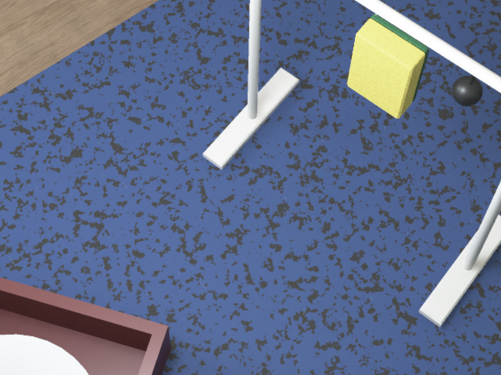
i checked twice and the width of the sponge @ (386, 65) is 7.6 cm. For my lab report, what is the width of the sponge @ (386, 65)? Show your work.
Actual span ≈ 7.6 cm, as given
There's nothing to calculate: the width is 7.6 cm.
